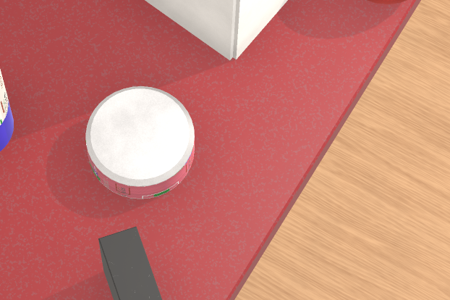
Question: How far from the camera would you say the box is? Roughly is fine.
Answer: 107 cm.

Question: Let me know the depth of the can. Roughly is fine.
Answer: 116 cm.

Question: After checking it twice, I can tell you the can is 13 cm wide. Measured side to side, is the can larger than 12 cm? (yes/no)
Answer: Yes.

